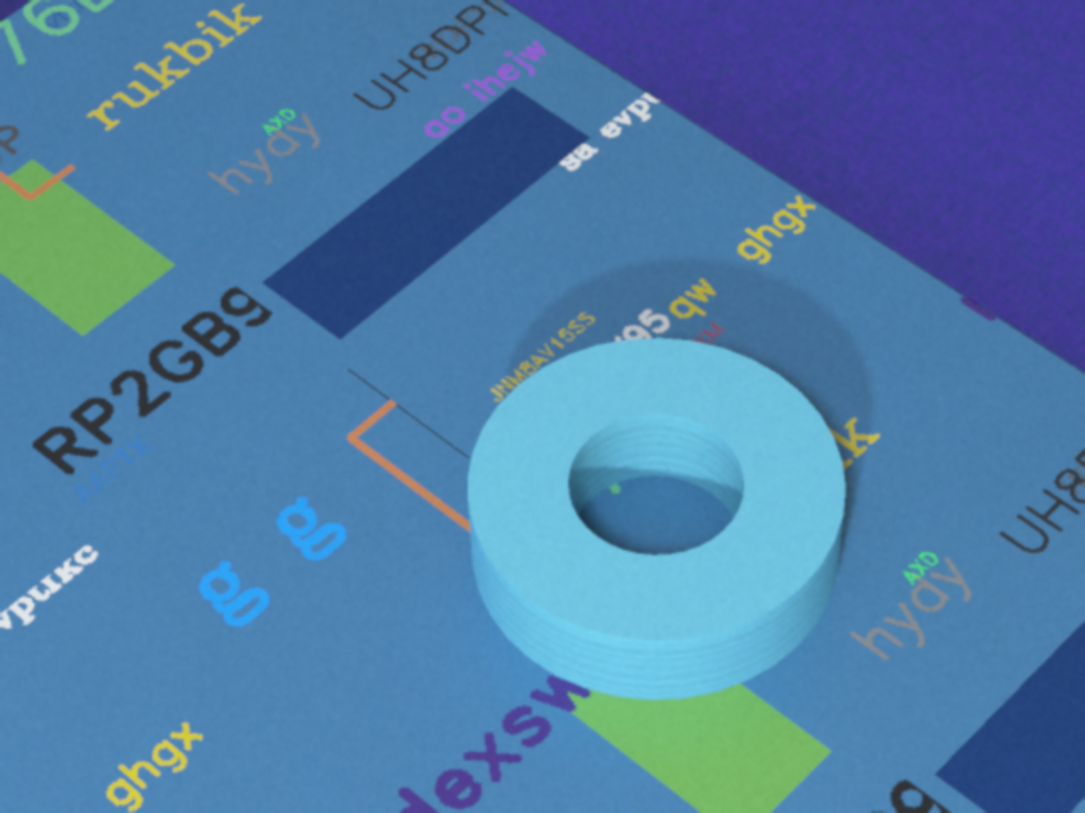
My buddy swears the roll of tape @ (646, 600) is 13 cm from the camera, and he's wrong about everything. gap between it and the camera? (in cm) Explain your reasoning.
Real size ≈ 6.7 cm
Endpoints: (470, 519), (841, 519)
Size in the image = 841 - 470 = 371 px
Focal length ≈ 3020 px
Depth = focal length · real size / size in the image = 3020 · 6.7 / 371 = 54.5 cm
